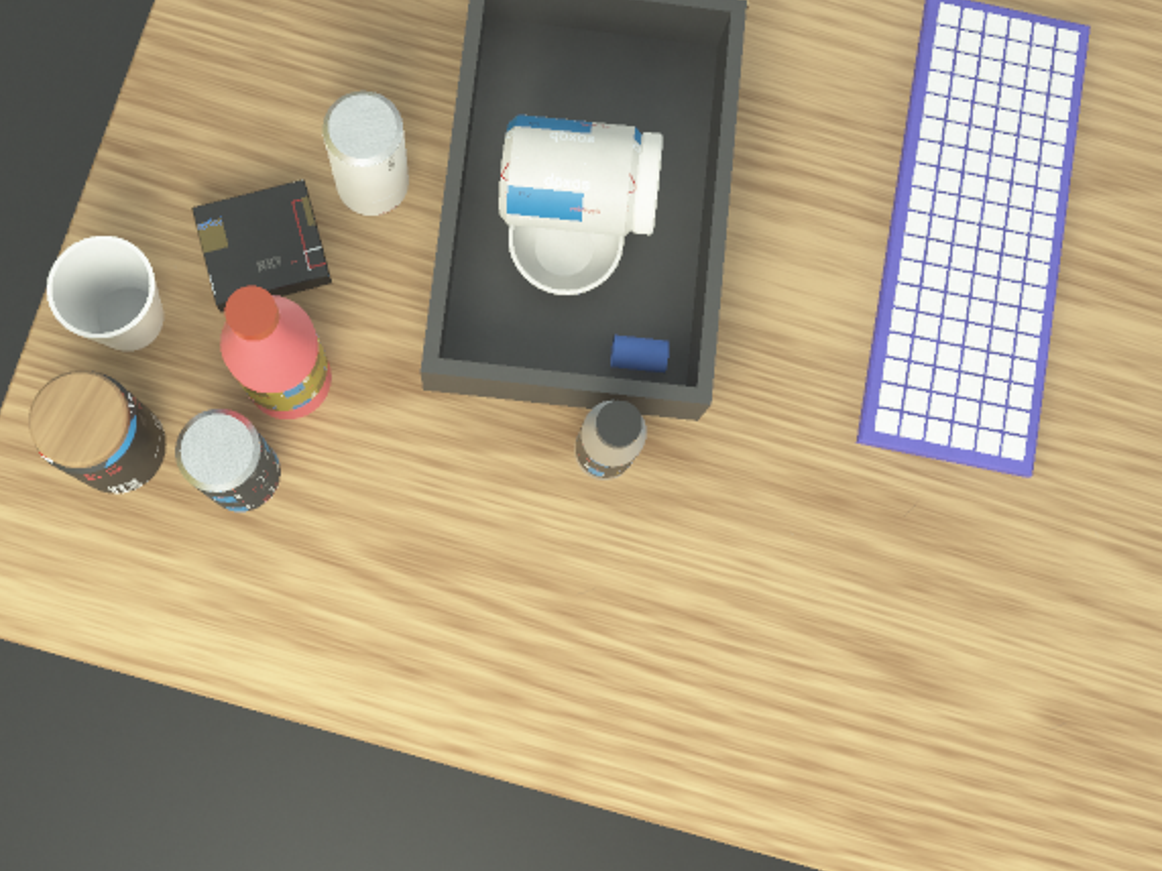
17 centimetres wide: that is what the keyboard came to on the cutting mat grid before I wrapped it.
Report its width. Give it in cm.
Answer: It's 17 centimetres.
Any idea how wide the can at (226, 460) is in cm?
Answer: 6.6 centimetres wide.
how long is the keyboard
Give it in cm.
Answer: 46.5 centimetres end to end.
